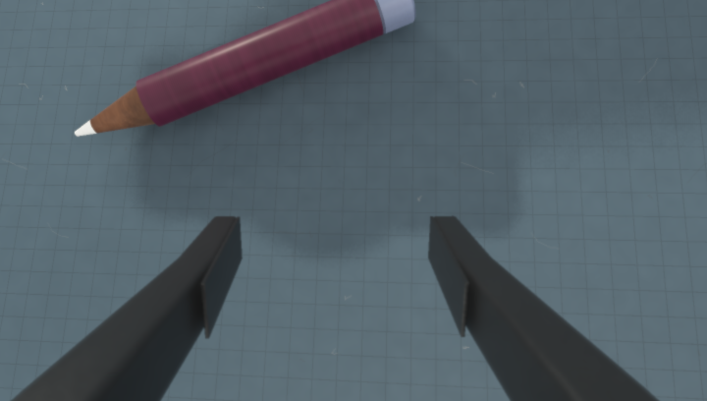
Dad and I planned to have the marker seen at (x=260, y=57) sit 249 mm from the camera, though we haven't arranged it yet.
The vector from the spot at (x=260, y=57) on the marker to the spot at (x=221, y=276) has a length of 98 mm.
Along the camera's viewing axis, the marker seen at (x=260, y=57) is 185 mm out.
